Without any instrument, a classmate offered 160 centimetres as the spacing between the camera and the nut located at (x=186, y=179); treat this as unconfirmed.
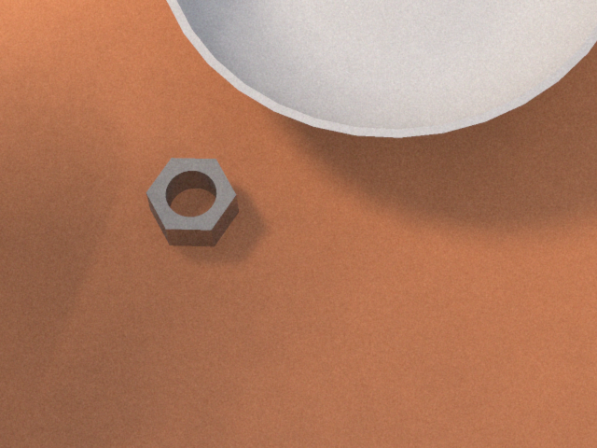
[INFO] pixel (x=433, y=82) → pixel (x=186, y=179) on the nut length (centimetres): 9
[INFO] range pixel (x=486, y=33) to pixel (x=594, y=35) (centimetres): 5.2
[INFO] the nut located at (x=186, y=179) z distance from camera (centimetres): 79.4
